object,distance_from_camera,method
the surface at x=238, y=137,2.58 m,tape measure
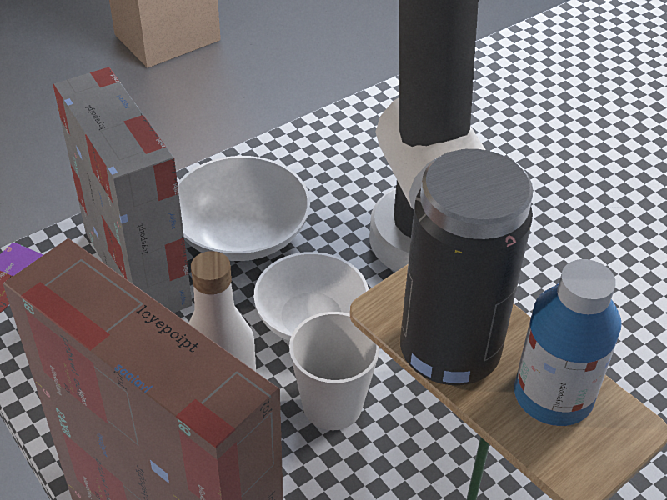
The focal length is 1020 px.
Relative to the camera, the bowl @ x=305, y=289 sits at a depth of 1.25 m.
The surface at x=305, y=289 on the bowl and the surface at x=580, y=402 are 0.57 m apart.
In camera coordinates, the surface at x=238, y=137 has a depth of 2.58 m.
